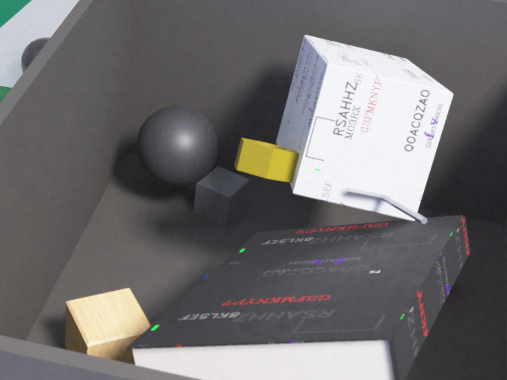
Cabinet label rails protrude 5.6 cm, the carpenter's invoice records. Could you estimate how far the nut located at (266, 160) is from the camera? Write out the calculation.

Real size ≈ 3.4 cm
Endpoints: (237, 153), (295, 168)
Size in pixels = √((295 - 237)² + (168 - 153)²) = 60 px
Focal length ≈ 1070 px
Distance from the camera = focal length × real size / size in pixels = 1070 × 3.4 / 60 = 60.6 cm
